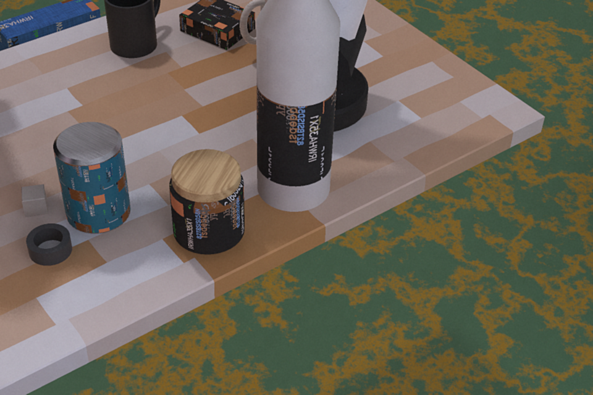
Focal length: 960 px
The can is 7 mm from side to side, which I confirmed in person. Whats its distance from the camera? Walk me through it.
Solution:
7 mm can't be right, so I'll go by the picture.
Physical size ~ 7.2 cm
Edge pixels: (59, 181), (125, 173)
Apparent size = sqrt((125 - 59)**2 + (181 - 173)**2) = 66 px
Depth = focal length * physical size / apparent size = 960 * 7.2 / 66 = 104.7 cm
